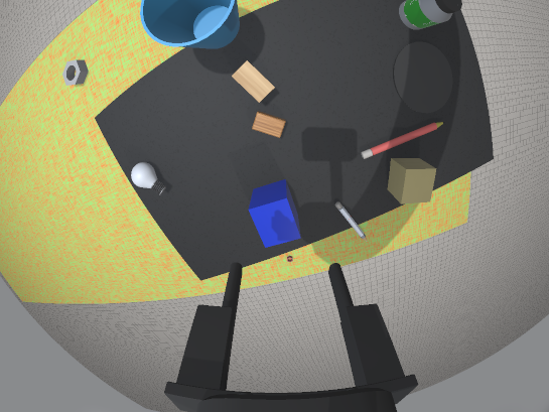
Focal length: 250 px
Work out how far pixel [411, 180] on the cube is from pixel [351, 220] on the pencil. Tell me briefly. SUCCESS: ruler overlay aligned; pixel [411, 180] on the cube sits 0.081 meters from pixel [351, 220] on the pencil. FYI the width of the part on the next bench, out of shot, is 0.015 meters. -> 0.081 meters
